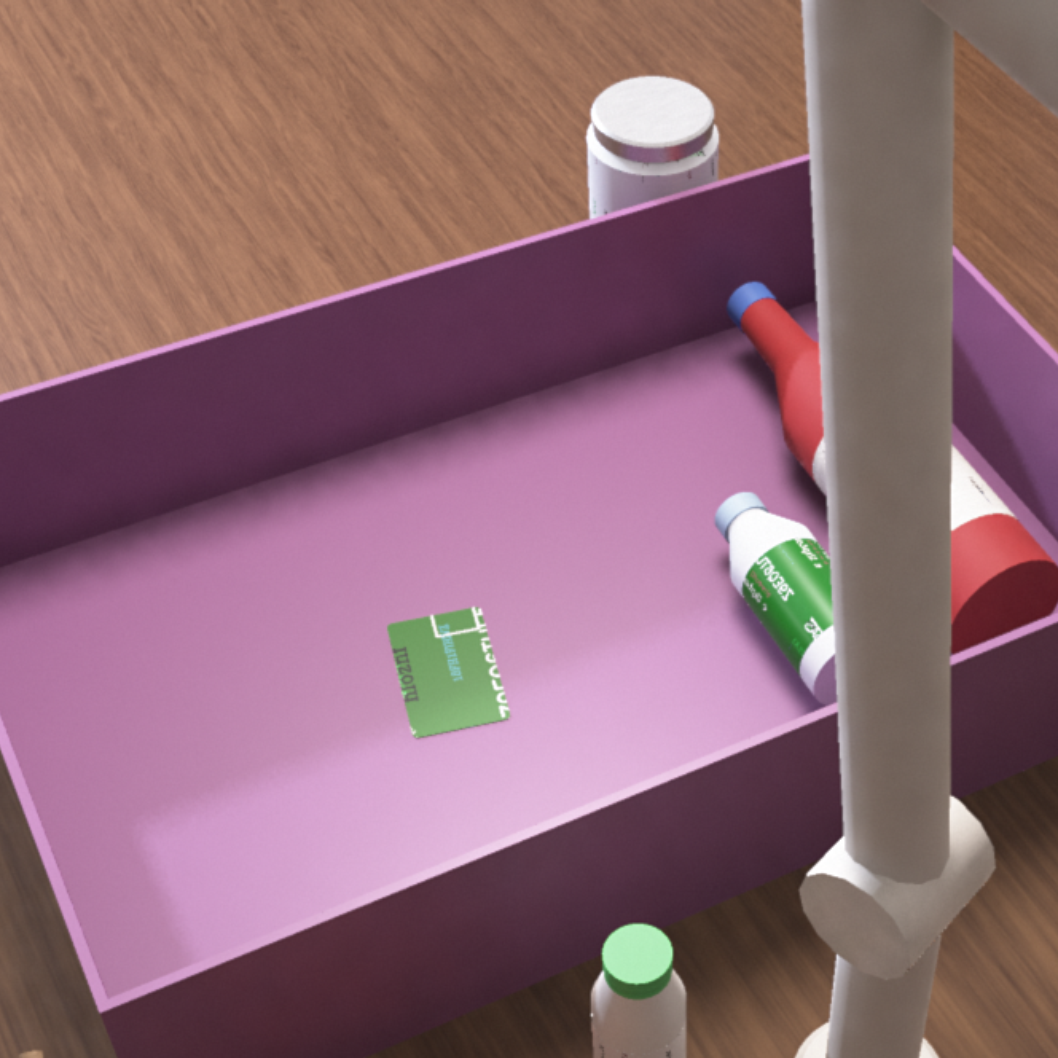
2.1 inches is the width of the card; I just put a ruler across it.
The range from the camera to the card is 44.1 inches.
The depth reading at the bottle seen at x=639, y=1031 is 34.5 inches.
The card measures 2.1 inches across.
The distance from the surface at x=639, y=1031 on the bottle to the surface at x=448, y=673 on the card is 12.2 inches.
